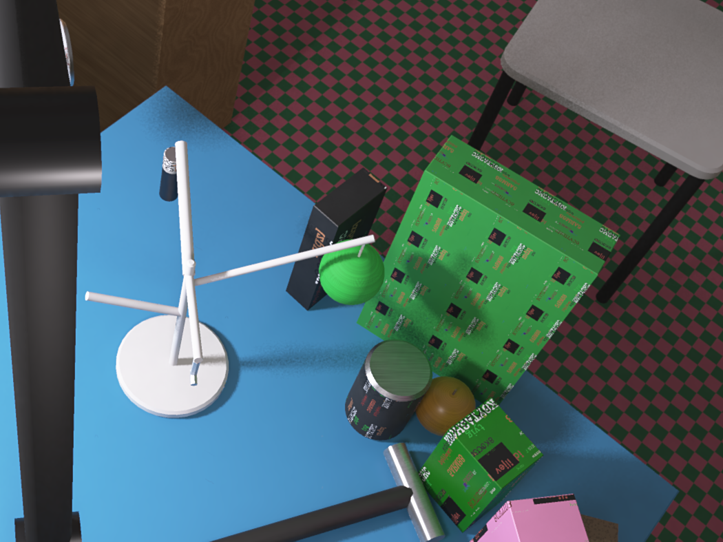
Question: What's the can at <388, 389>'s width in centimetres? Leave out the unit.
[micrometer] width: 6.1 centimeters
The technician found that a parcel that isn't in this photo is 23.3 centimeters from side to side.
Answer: 6.1

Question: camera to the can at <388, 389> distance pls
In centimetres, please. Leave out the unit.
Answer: 100.1

